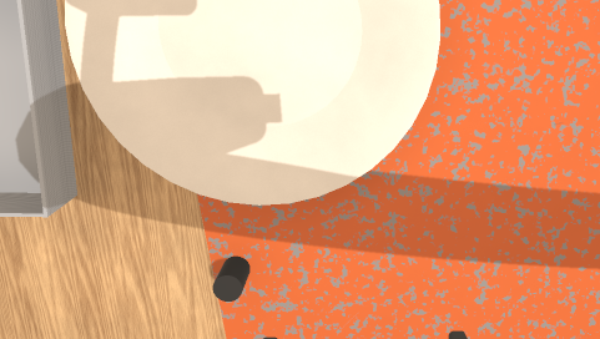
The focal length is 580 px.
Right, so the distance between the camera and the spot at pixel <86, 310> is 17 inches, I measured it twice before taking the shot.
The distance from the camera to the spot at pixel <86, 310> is 17 inches.
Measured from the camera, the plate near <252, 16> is 13.7 inches away.
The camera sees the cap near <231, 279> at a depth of 15 inches.
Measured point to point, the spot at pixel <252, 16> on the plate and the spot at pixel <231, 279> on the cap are 6.5 inches apart.
